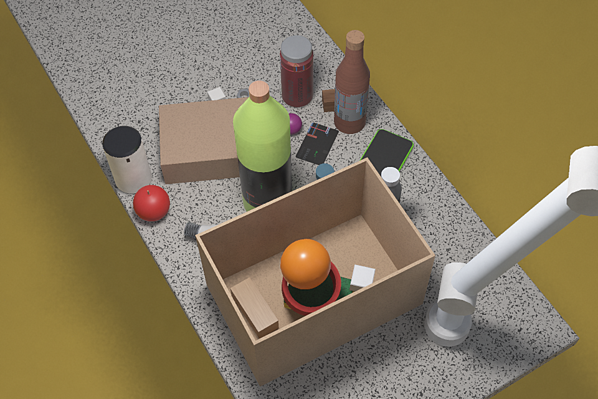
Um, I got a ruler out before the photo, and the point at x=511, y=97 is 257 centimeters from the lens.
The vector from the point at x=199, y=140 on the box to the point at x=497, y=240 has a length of 60 centimeters.
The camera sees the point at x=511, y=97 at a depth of 257 centimeters.
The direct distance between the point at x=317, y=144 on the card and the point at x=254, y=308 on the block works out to 36 centimeters.
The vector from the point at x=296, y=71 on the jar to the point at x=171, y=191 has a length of 31 centimeters.
